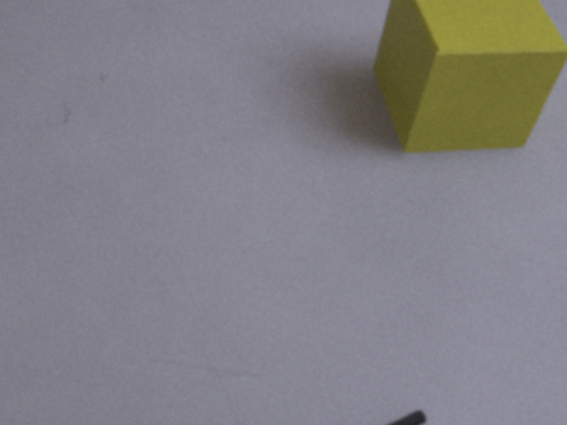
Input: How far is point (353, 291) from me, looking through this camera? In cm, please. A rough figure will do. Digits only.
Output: 18
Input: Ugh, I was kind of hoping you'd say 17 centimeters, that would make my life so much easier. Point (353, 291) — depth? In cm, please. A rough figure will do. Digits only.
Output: 18
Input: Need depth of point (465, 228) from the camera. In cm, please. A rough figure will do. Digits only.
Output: 19
